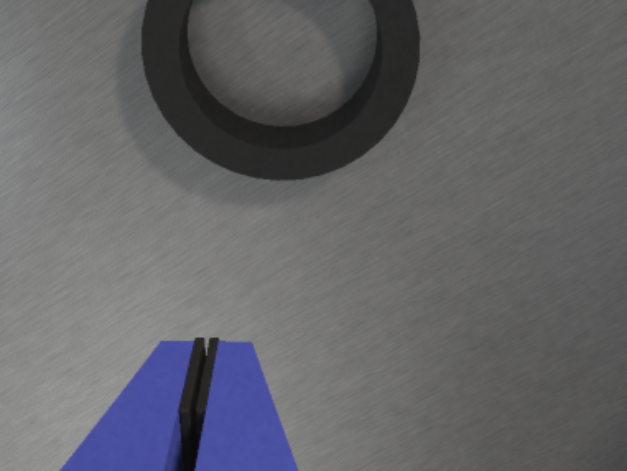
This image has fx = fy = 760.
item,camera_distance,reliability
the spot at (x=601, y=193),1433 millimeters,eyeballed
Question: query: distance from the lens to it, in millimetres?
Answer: 338 millimeters.

